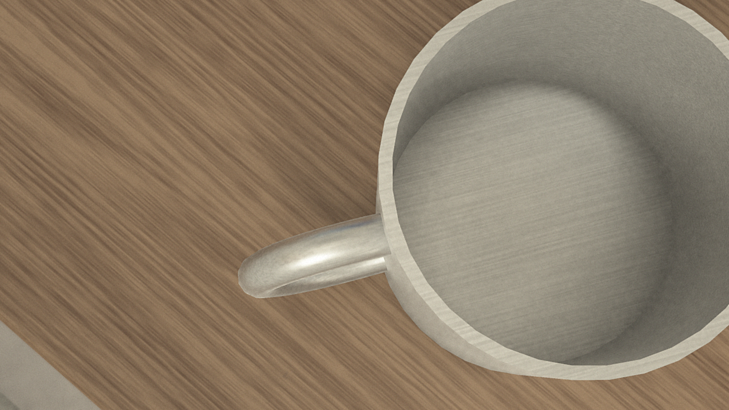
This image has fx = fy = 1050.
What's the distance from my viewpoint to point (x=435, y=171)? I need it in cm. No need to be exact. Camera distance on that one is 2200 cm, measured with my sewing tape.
2200 cm can't be right. It looks like about 30 cm.

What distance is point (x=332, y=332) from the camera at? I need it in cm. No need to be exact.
30 cm

